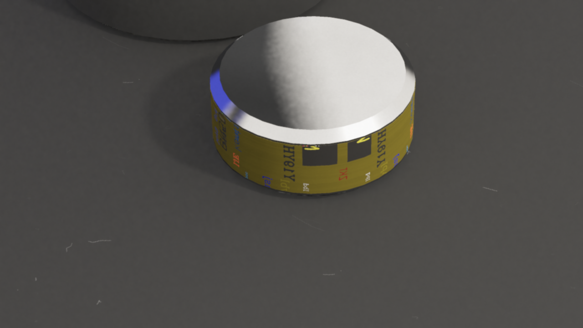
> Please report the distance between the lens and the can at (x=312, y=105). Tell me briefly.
That's 674 mm.
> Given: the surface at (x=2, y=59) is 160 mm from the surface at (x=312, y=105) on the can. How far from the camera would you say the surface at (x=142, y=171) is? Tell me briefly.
The camera is 680 mm from the surface at (x=142, y=171).
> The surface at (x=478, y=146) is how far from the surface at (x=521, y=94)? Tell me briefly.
I get 41 mm.
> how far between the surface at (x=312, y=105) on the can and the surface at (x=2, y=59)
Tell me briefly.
160 mm, going by the figure you gave.
